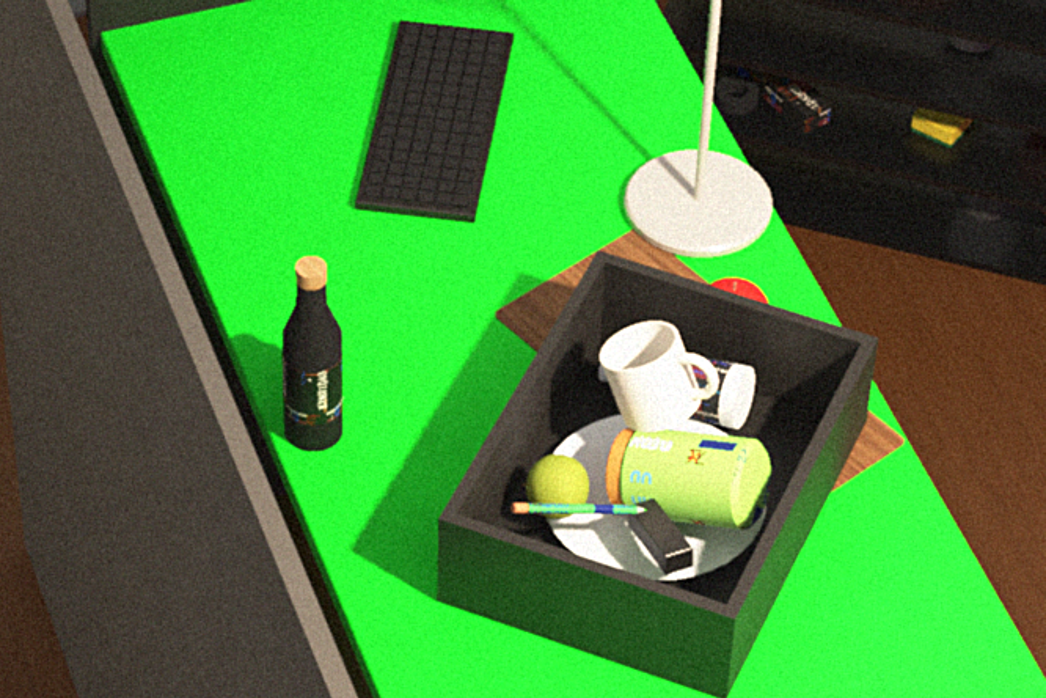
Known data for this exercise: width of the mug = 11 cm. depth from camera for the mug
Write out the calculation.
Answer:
Physical size = 11.0 cm, as given
Opposite edges: (614, 394), (693, 355)
Size in pixels = √((693 - 614)² + (394 - 355)²) = 88 px
Focal length ≈ 3760 px
Depth = focal length · physical size / size in pixels = 3760 · 11.0 / 88 = 470.0 cm
